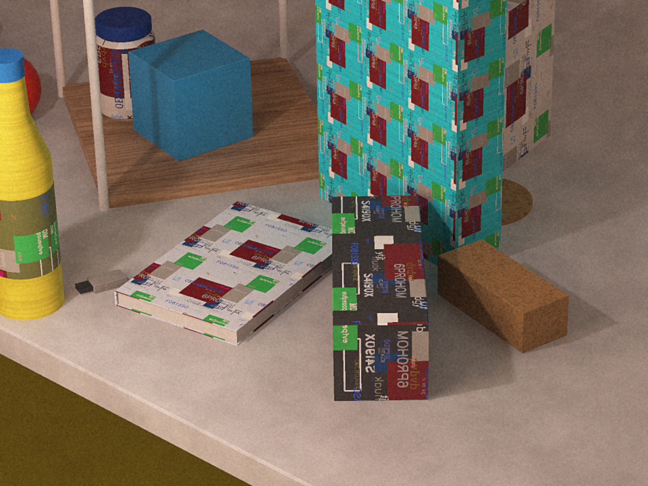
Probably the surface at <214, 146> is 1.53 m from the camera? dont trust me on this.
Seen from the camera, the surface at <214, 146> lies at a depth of 2.05 m.
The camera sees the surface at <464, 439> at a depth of 1.66 m.
